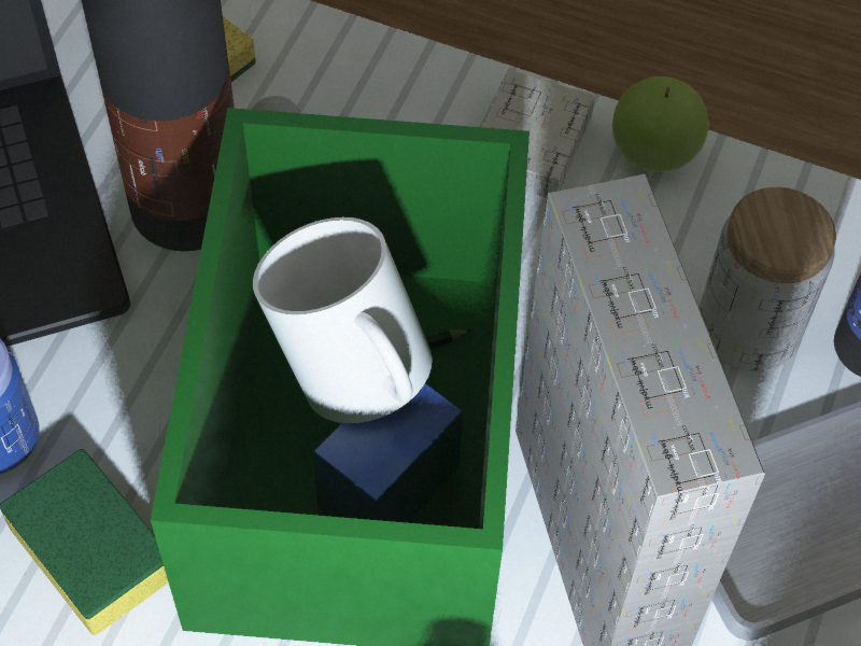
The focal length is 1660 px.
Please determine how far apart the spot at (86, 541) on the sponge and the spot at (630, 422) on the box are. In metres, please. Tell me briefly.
Around 0.408 m.

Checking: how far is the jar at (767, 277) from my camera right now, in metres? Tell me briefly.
1.095 m, roughly.

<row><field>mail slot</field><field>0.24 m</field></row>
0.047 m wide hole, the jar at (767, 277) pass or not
No.

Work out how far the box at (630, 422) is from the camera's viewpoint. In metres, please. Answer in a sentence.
Its depth is about 0.849 m.

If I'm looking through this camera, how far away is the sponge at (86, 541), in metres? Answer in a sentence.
It's roughly 1.078 m from the lens.

